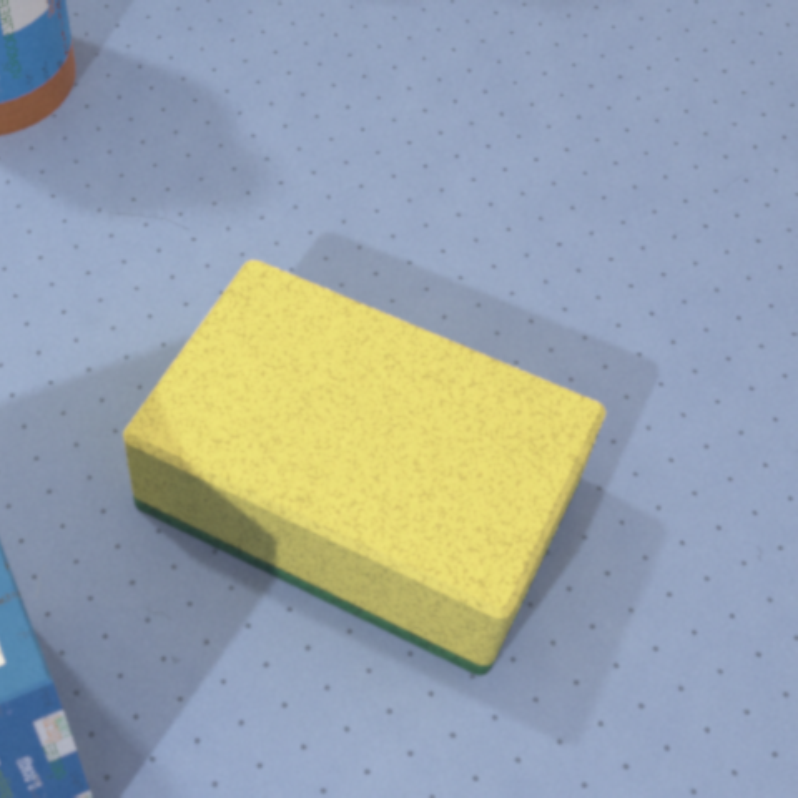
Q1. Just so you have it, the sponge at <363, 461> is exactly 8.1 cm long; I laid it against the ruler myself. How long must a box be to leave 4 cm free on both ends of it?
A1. 16.1 cm

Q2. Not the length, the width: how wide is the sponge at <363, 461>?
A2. 5.8 cm

